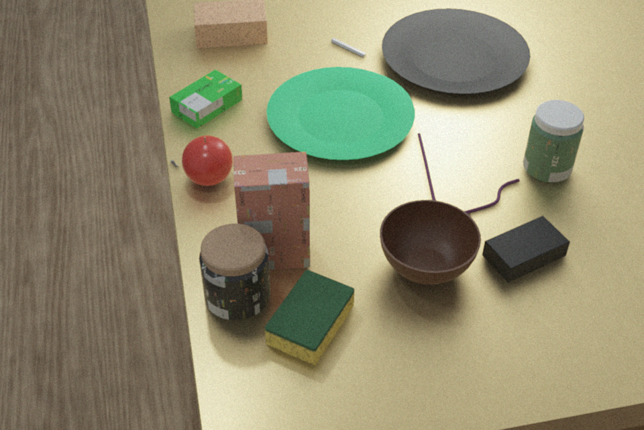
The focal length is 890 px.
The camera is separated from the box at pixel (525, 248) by 124.4 cm.
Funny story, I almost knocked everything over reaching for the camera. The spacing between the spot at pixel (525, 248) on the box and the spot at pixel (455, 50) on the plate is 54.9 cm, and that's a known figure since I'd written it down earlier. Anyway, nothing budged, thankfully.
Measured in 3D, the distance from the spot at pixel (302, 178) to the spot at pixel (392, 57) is 55.1 cm.
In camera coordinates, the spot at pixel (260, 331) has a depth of 124.6 cm.
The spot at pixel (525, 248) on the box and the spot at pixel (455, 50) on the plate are 54.9 cm apart.
